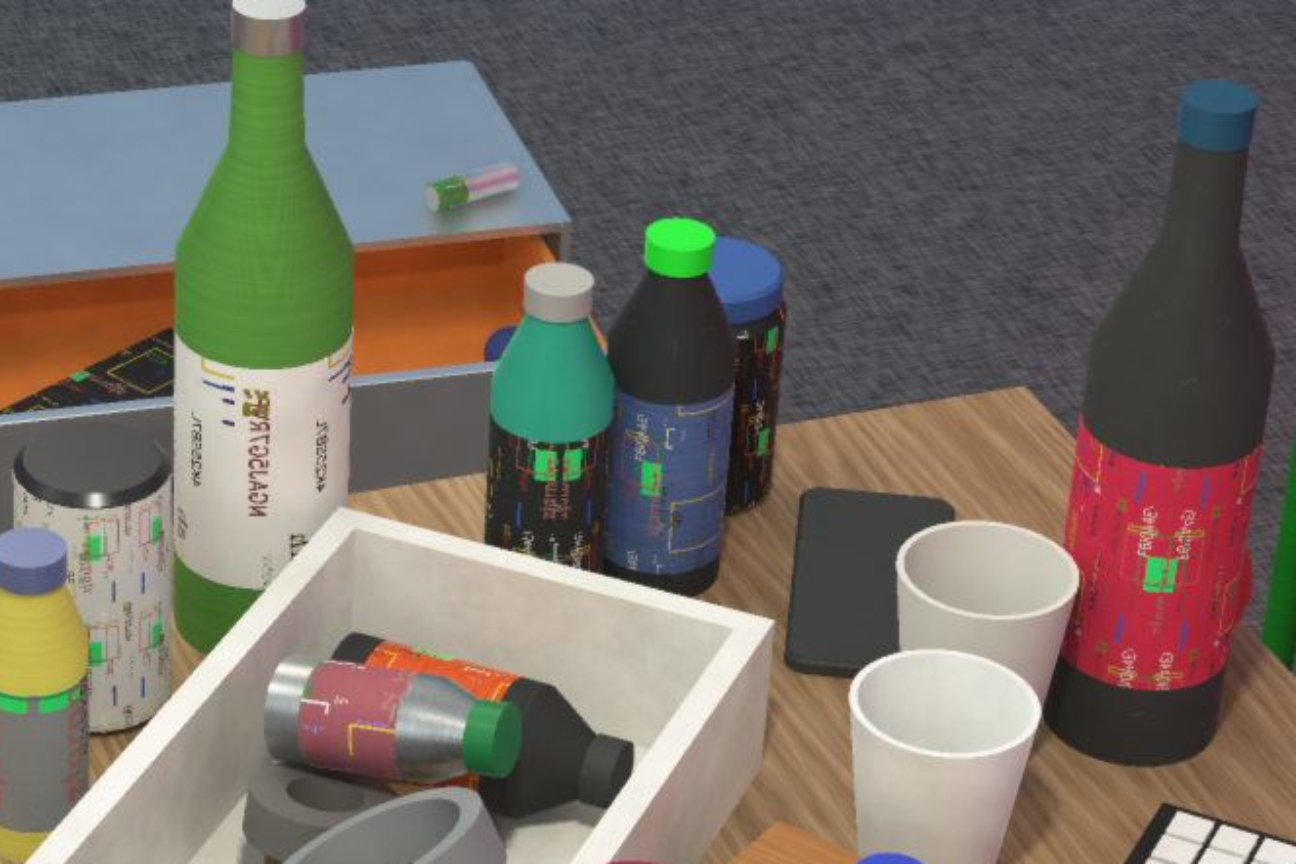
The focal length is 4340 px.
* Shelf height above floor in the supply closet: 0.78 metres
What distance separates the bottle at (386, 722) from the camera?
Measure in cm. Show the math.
Physical span ≈ 10.2 cm
Edges: (266, 705), (518, 741)
Apparent span = sqrt((518 - 266)^2 + (741 - 705)^2) = 255 px
Depth = focal length * physical span / apparent span = 4340 * 10.2 / 255 = 173.6 cm
